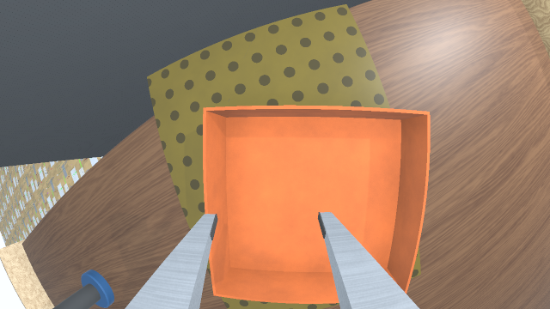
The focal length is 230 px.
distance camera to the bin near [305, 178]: 0.28 m
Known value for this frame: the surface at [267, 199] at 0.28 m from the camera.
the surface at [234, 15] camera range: 0.6 m
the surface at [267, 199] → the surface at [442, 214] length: 0.25 m
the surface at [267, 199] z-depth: 0.28 m
